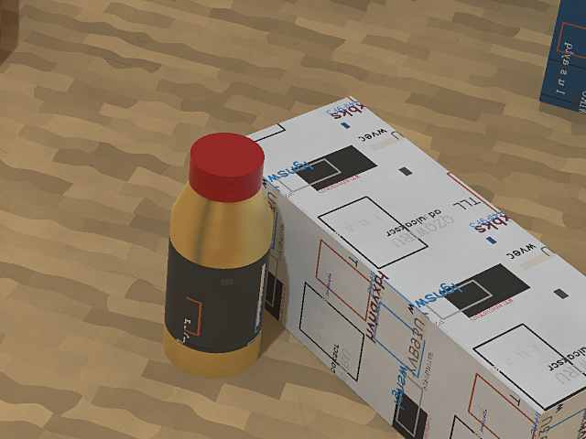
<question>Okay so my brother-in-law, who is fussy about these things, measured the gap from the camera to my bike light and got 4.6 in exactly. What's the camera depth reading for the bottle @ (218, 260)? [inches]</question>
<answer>That's 27.8 in.</answer>
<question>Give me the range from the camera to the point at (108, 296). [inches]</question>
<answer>I'd estimate 30.8 in.</answer>
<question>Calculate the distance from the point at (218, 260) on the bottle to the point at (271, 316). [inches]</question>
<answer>3.3 in or so.</answer>
